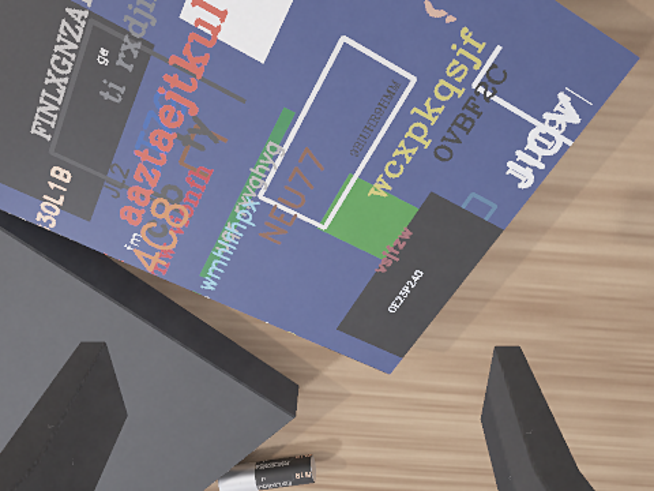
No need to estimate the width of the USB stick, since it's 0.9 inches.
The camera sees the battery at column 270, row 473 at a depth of 11.3 inches.
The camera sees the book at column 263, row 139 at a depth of 7.4 inches.
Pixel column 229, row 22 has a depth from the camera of 6.7 inches.
